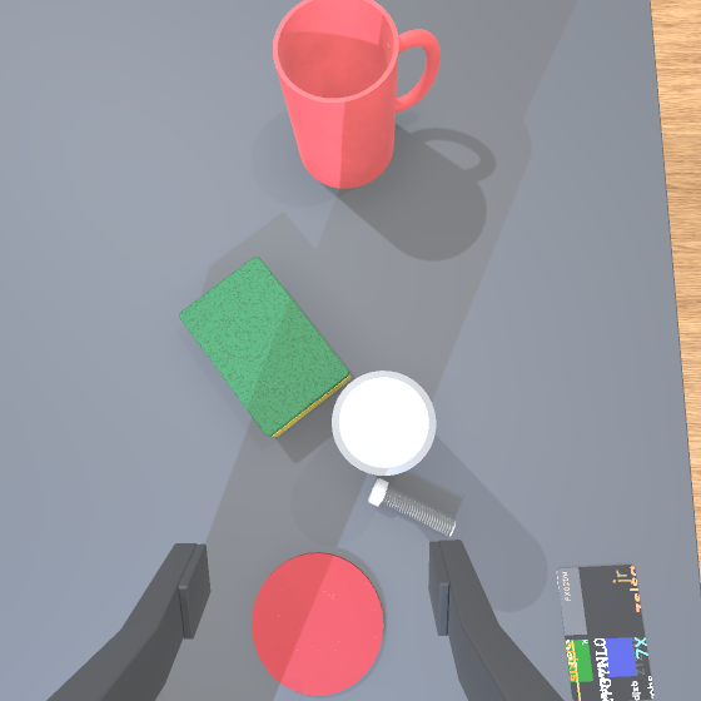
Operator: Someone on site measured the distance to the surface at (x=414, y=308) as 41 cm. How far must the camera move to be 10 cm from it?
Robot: That would be 31 cm.
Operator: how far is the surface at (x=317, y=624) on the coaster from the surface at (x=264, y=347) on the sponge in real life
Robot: Straight line: 19.9 cm.
